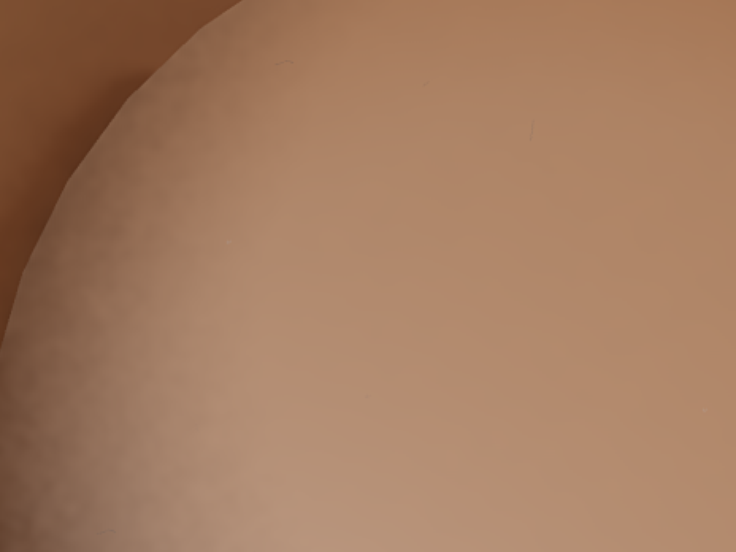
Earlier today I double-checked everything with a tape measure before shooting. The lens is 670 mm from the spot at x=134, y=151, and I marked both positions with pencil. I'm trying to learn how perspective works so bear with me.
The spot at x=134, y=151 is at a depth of 670 mm.
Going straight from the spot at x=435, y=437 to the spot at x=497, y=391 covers 12 mm.
